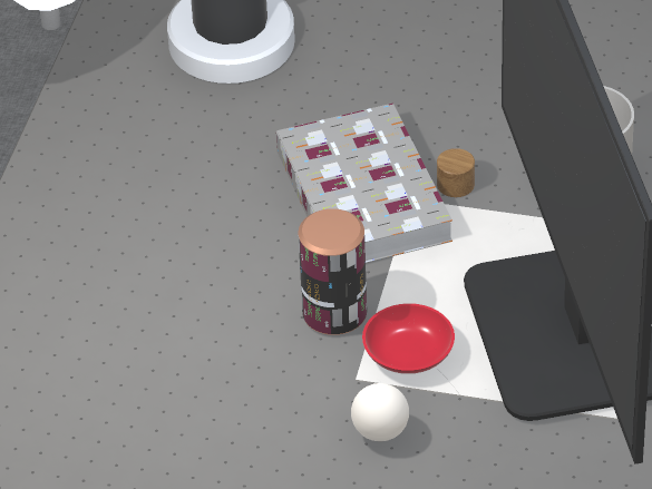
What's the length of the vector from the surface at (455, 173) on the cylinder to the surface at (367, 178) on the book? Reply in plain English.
The direct distance between the surface at (455, 173) on the cylinder and the surface at (367, 178) on the book works out to 0.09 metres.
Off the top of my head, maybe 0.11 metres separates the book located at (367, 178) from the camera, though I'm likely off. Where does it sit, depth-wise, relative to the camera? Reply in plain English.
The range from the camera to the book located at (367, 178) is 3.17 metres.
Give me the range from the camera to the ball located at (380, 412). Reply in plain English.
The depth of the ball located at (380, 412) is 2.91 metres.
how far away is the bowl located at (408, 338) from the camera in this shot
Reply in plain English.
Along the camera's viewing axis, the bowl located at (408, 338) is 3.04 metres out.
